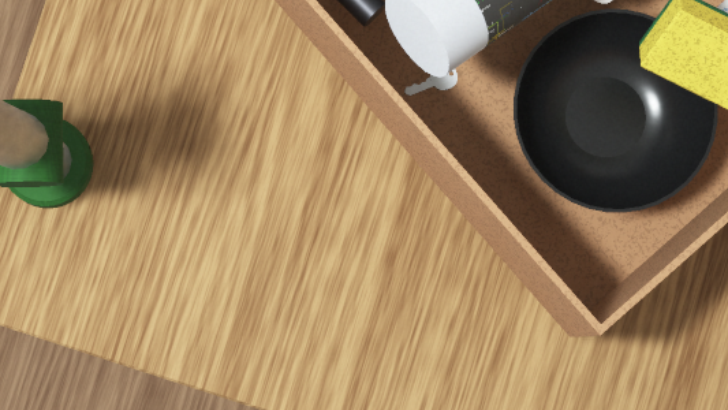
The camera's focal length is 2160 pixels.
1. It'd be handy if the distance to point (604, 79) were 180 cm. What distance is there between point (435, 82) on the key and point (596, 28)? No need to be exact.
Approx. 14 cm.
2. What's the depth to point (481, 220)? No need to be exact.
Approx. 177 cm.
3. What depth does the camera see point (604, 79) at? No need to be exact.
Approx. 185 cm.
